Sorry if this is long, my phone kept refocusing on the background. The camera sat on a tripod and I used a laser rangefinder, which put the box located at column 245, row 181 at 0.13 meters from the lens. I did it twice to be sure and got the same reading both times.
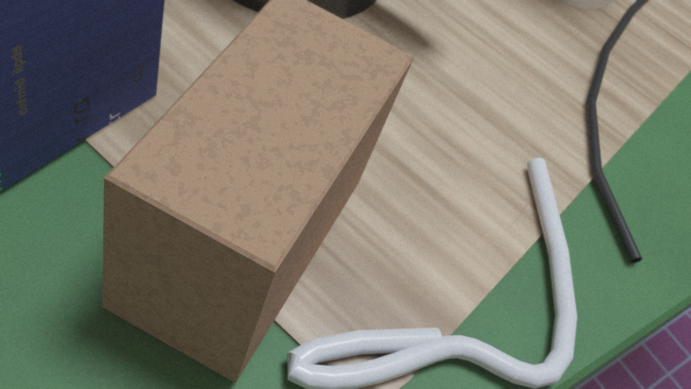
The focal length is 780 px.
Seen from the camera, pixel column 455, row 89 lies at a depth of 0.23 meters.
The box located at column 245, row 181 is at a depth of 0.13 meters.
